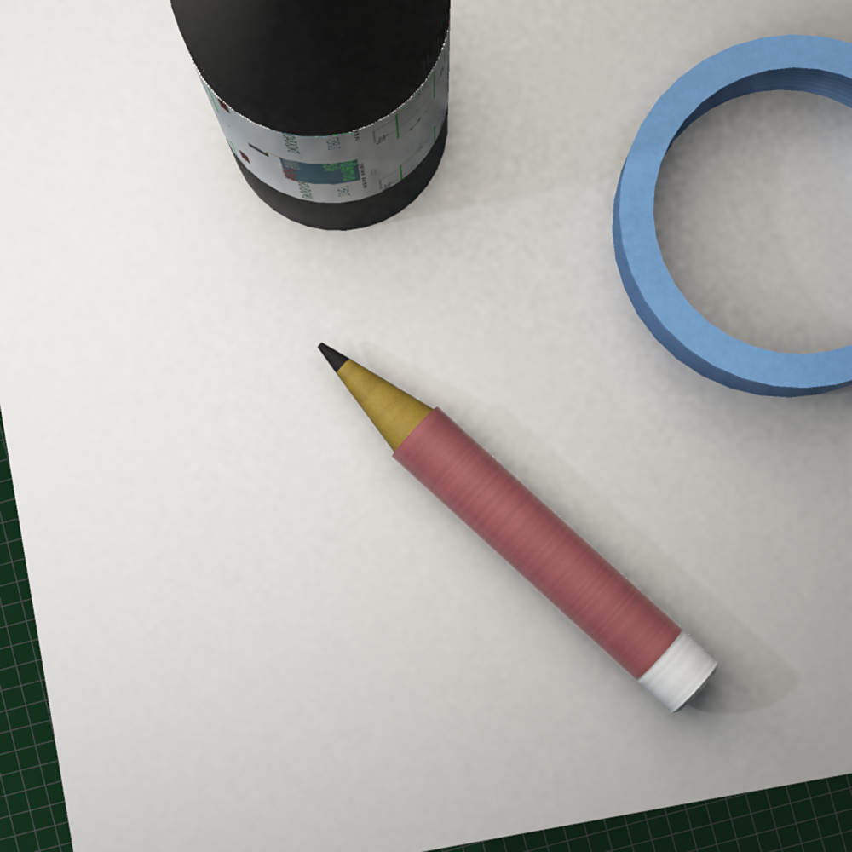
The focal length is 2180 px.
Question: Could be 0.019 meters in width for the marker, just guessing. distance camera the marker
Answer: ~0.57 meters

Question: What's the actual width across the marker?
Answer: ~0.018 meters

